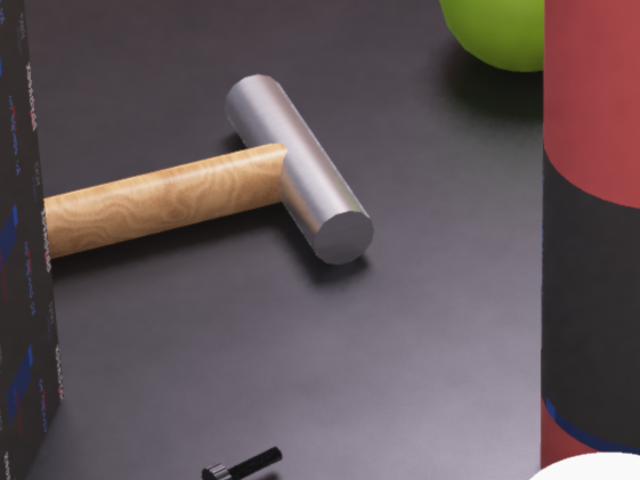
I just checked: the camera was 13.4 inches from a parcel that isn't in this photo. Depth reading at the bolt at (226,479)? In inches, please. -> approx. 50.7 inches
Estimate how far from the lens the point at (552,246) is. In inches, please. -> approx. 48.1 inches
